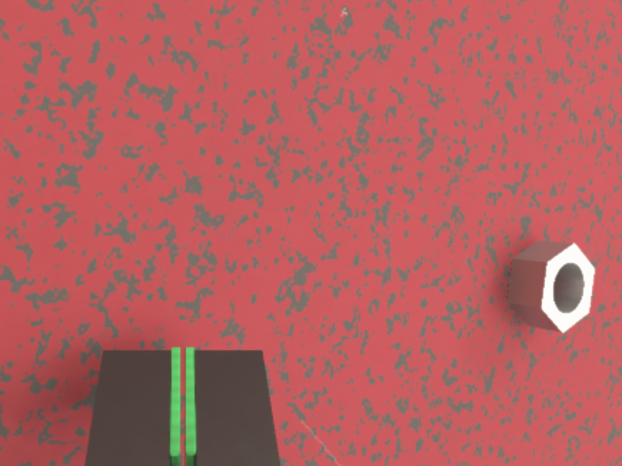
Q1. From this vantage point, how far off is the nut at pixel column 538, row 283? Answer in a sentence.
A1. That's 19.6 cm.

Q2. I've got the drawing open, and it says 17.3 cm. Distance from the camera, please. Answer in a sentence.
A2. I'll go with the given 17.3 cm.

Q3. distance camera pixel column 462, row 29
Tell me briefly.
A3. Depth: 16.4 cm.

